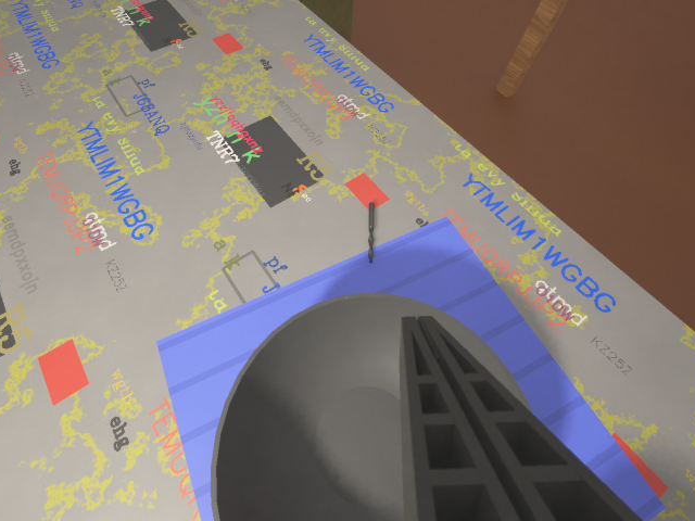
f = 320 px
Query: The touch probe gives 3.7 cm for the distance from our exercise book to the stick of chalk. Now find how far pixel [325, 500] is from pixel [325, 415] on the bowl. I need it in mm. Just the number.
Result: 53
